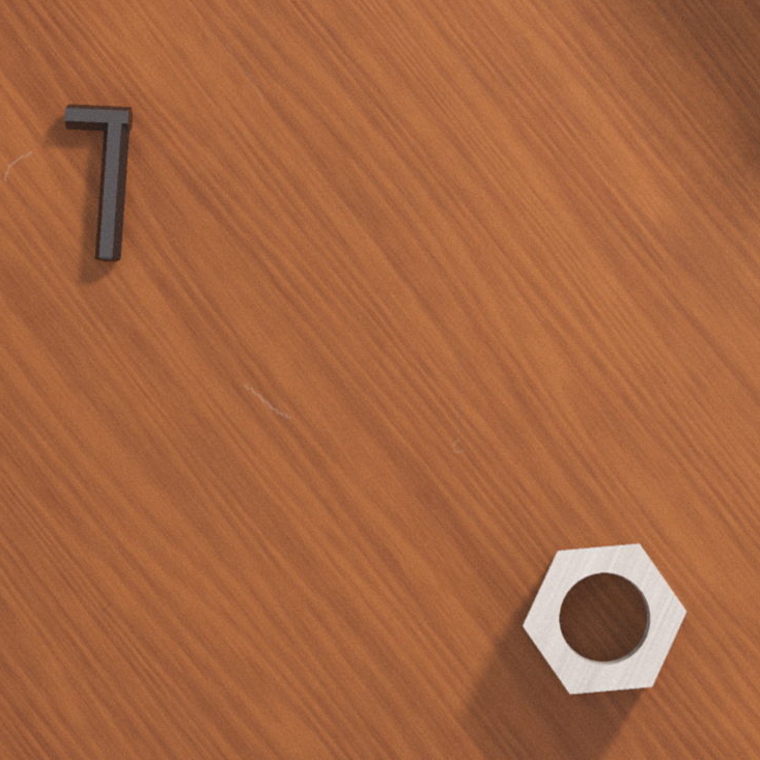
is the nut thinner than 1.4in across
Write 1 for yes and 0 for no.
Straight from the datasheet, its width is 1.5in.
0
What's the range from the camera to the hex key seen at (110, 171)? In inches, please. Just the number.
23.7
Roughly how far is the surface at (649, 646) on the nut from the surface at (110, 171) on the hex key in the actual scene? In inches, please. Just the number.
7.9
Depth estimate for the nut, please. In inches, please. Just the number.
22.8
